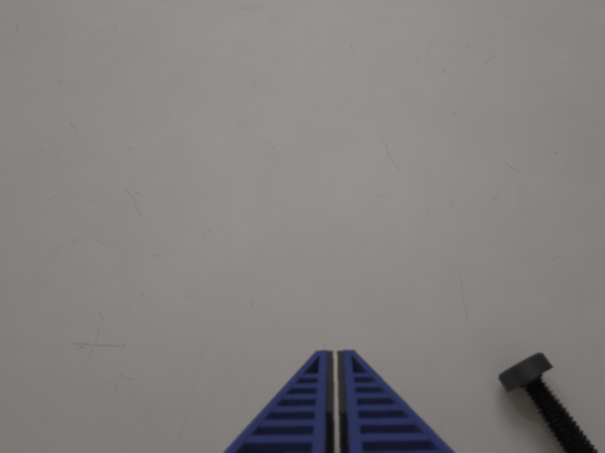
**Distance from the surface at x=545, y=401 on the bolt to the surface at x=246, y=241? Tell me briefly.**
About 11.2 centimeters.

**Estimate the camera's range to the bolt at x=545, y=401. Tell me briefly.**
11 centimeters, roughly.

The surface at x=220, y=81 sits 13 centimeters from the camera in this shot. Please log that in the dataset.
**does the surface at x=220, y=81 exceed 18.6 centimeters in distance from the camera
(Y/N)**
N

